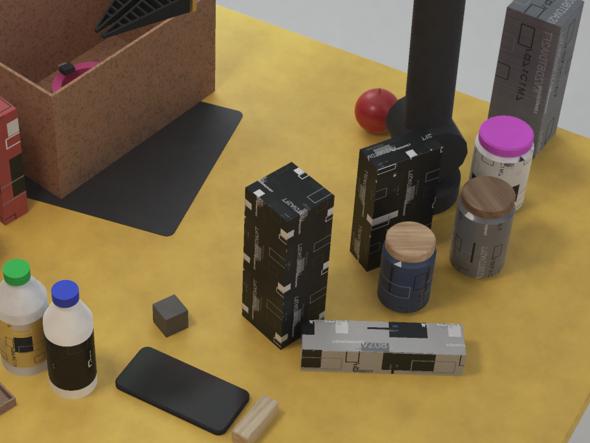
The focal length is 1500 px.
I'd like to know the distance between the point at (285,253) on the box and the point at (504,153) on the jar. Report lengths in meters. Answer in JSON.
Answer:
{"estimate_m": 0.37}
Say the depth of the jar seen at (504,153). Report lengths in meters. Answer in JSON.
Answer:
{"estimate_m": 1.84}
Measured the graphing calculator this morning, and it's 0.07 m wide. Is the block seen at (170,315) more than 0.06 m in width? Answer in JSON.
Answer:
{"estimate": false}
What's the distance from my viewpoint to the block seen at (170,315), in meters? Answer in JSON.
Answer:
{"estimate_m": 1.76}
